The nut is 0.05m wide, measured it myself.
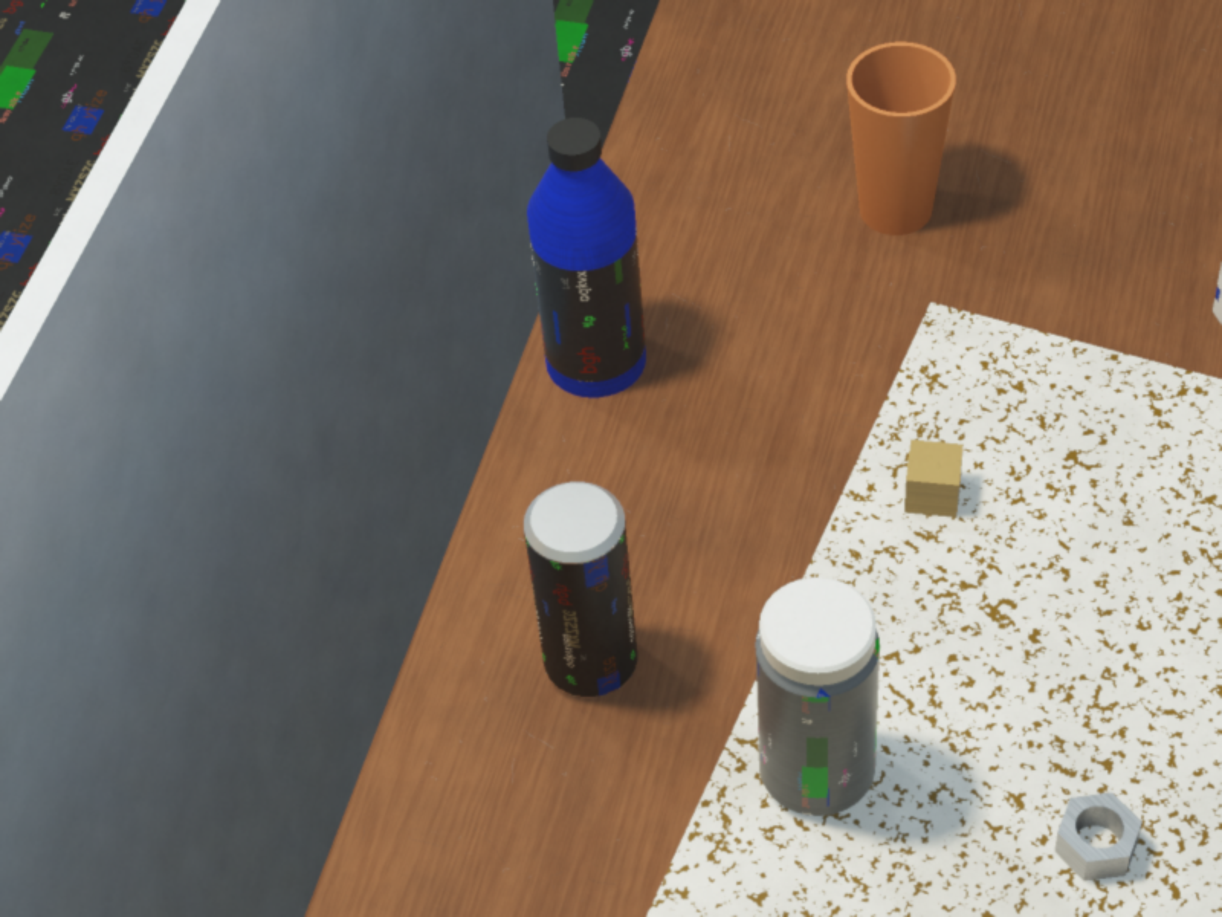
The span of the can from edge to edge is 0.07m.
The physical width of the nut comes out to 0.05m.
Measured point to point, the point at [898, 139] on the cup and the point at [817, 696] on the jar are 0.55m apart.
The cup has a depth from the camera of 1.93m.
